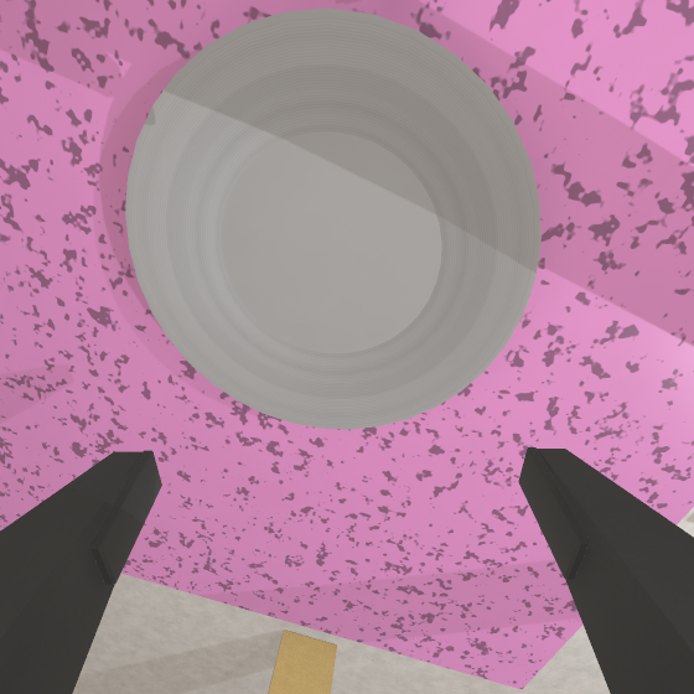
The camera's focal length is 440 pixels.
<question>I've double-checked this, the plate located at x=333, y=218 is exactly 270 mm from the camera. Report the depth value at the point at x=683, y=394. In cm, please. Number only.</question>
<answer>29.9</answer>
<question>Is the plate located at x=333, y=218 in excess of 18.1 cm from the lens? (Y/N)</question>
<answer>Y.</answer>
